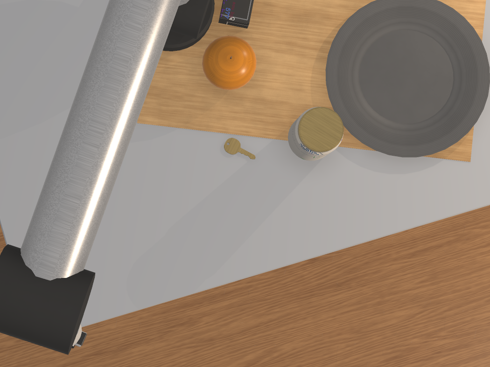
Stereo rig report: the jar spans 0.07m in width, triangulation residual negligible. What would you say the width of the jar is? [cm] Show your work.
Actual span ≈ 7.0 cm (as stated)
No estimate is needed, so the answer is 7.0 cm.
